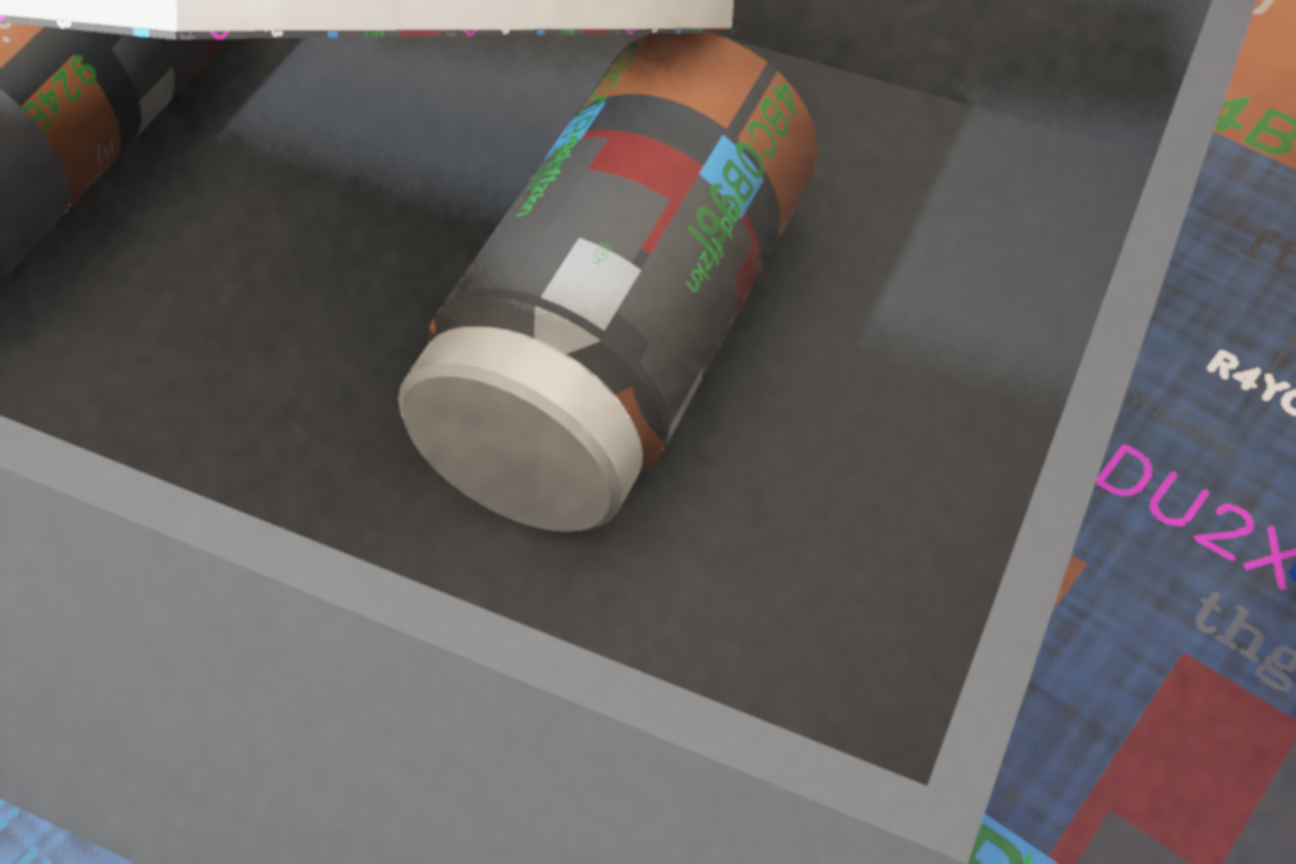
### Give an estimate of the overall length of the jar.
about 13cm

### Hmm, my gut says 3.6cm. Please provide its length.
about 13cm

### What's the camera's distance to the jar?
about 33.4cm

